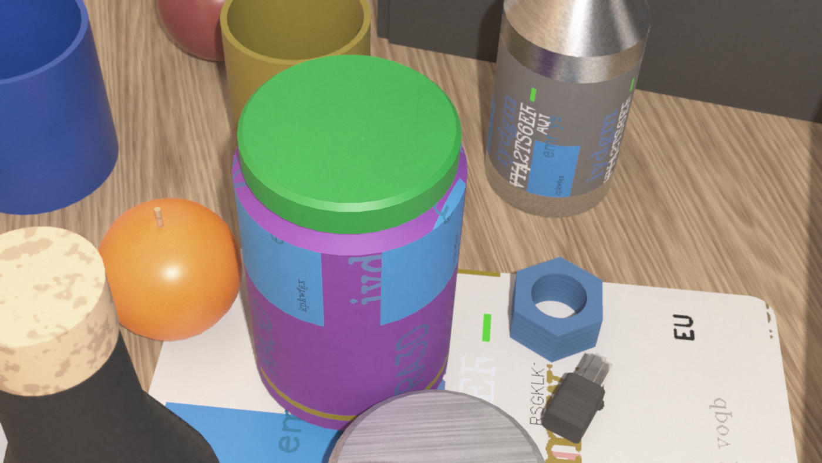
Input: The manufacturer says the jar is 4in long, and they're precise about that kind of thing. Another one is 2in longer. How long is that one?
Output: 6in
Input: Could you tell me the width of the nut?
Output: 1in
